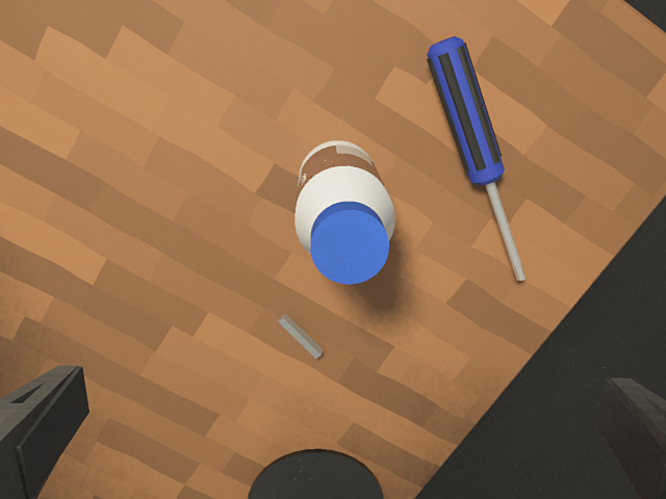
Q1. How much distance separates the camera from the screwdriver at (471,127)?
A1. Around 31.2cm.

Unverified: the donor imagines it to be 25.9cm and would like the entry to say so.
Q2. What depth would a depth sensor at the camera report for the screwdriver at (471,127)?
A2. Around 31.2cm.

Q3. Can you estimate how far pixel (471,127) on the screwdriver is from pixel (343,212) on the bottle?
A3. Around 12cm.

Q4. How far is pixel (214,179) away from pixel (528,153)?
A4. Around 17.5cm.

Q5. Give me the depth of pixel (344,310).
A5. Around 36.7cm.

